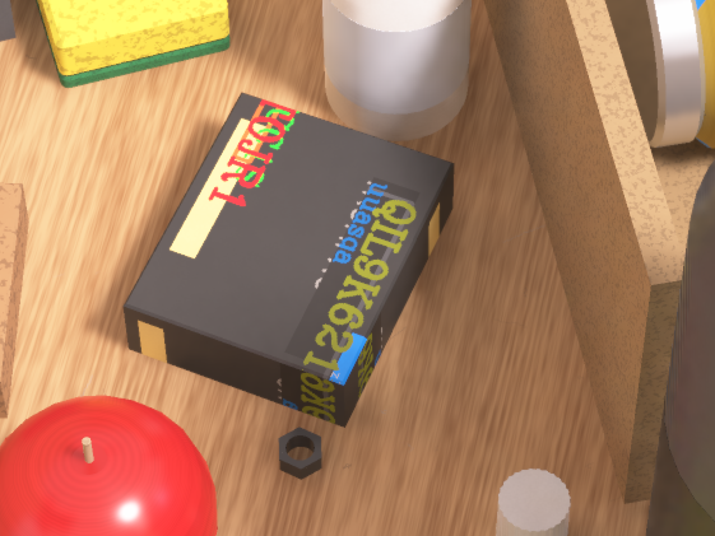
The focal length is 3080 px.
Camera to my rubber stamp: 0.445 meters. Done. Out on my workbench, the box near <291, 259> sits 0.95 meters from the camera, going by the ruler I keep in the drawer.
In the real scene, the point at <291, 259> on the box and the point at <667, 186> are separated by 0.129 meters, point to point.
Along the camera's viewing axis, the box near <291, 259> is 0.95 meters out.
